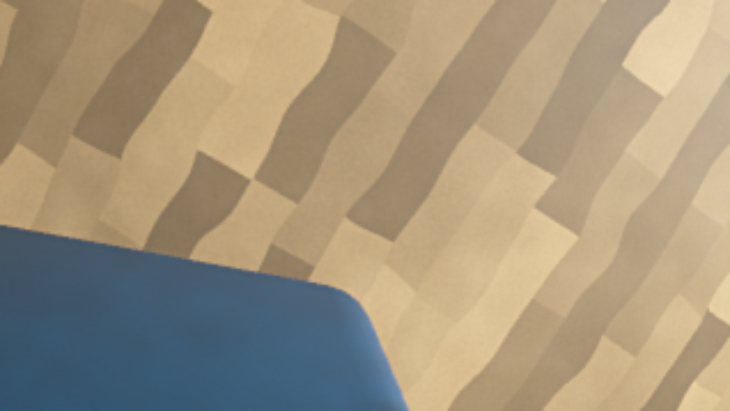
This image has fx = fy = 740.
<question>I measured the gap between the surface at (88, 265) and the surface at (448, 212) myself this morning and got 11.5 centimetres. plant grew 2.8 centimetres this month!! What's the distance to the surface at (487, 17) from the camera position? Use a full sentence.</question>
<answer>The distance between the lens and the surface at (487, 17) is 23 centimetres.</answer>
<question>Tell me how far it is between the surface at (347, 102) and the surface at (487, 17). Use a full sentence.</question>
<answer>In the real scene, the surface at (347, 102) and the surface at (487, 17) are separated by 5.3 centimetres, point to point.</answer>
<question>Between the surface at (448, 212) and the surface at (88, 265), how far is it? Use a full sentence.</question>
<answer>Measured in 3D, the distance from the surface at (88, 265) to the surface at (448, 212) is 11.5 centimetres.</answer>
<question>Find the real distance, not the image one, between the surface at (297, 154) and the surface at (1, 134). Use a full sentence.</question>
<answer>The straight-line distance between the surface at (297, 154) and the surface at (1, 134) is 9.5 centimetres.</answer>
